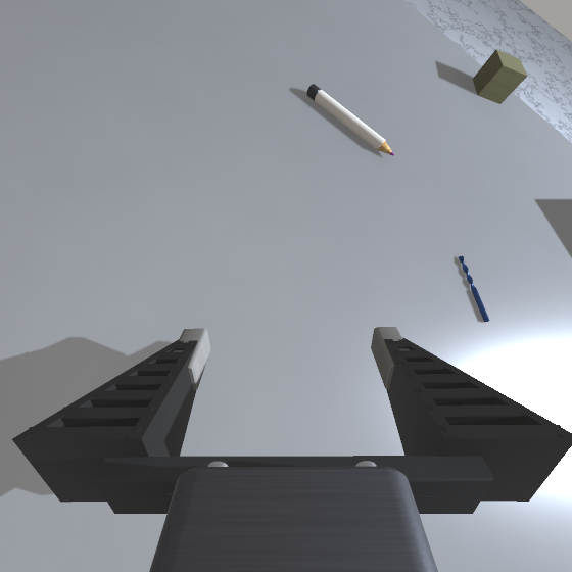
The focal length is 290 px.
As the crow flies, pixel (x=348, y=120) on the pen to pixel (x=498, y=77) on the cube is 218 millimeters.
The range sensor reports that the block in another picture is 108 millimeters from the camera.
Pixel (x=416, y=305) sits 194 millimeters from the camera.
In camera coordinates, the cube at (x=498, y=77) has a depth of 323 millimeters.
